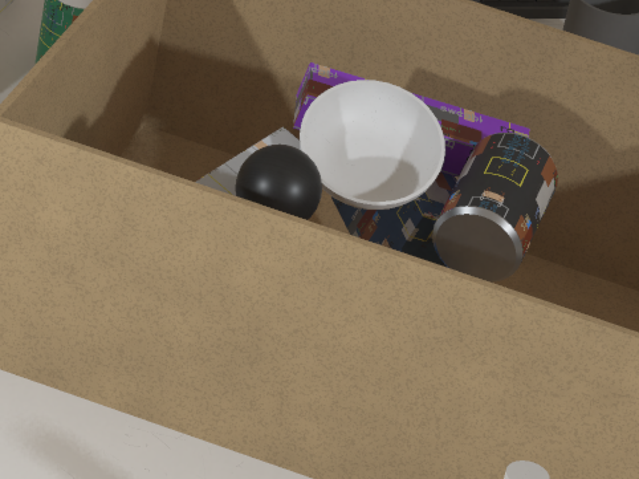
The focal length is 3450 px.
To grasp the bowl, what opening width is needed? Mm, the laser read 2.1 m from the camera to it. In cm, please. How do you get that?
Depth = 210.0 cm (as stated)
Opposite edges: (319, 172), (430, 111)
Apparent span = √((430 − 319)² + (172 − 111)²) = 127 px
Physical span = depth × apparent span ÷ focal length = 210.0 × 127 ÷ 3450 = 7.7 cm
